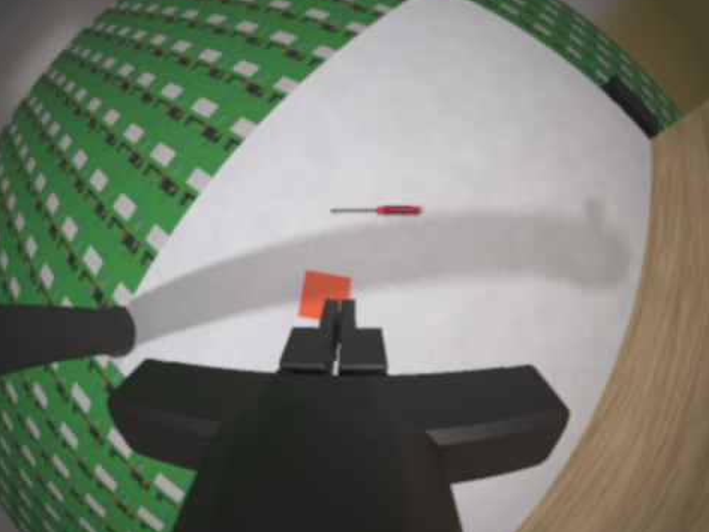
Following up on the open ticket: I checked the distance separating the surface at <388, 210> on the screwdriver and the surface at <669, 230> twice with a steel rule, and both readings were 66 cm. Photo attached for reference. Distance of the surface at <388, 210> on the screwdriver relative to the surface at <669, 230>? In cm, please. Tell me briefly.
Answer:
66 cm
